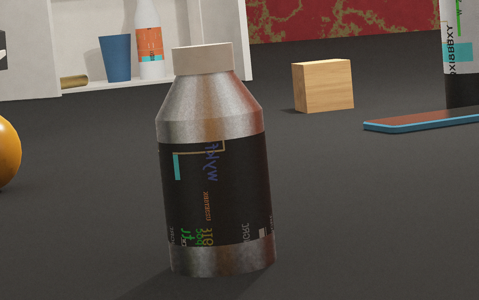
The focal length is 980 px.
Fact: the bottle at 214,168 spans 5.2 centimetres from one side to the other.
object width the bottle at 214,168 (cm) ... 5.2
